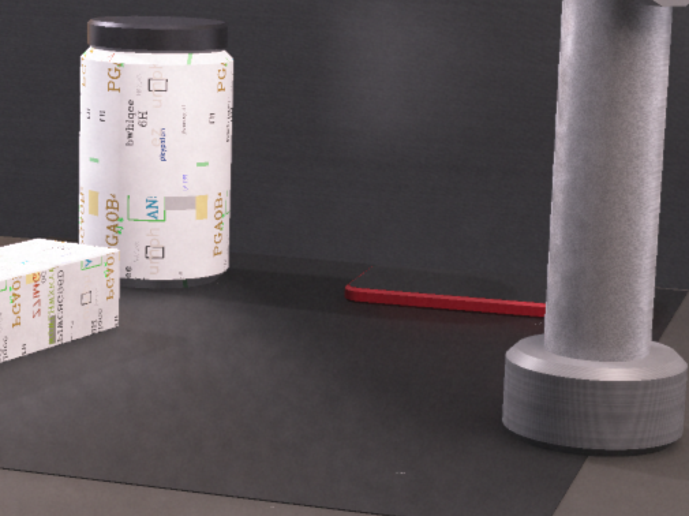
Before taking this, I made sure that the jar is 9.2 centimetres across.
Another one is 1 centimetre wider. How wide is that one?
That would be 10.2 centimetres.

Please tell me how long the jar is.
It's 16.5 centimetres long.

